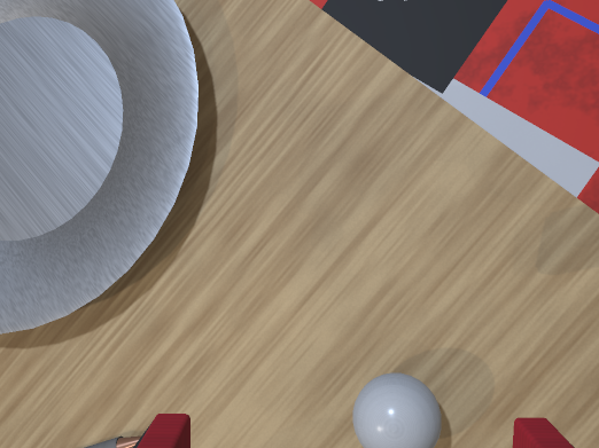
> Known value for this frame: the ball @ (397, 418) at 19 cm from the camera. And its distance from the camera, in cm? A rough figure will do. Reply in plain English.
Seen from the camera, the ball @ (397, 418) lies at a depth of 19 cm.
